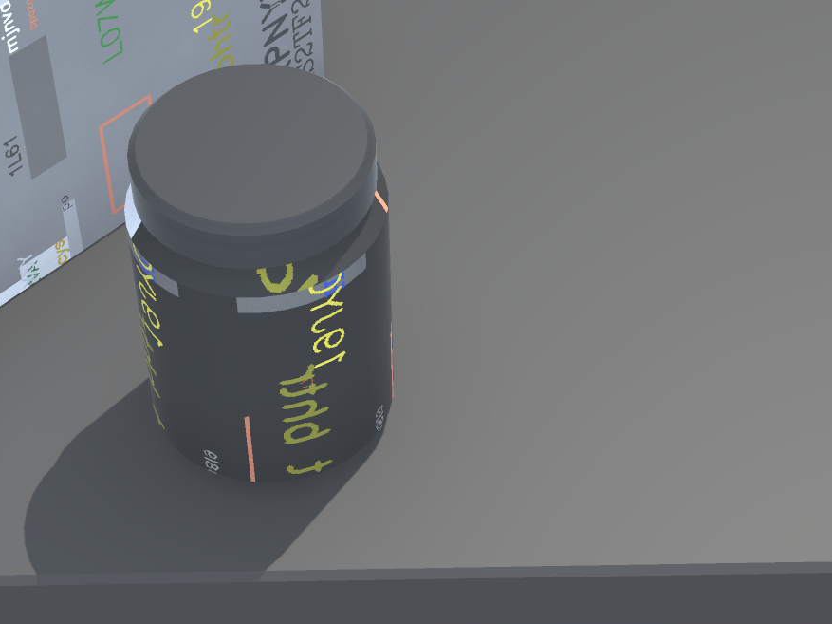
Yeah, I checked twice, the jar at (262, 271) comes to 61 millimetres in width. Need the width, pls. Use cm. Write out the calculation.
True span = 6.1 cm (your figure)
So the width is 6.1 cm.
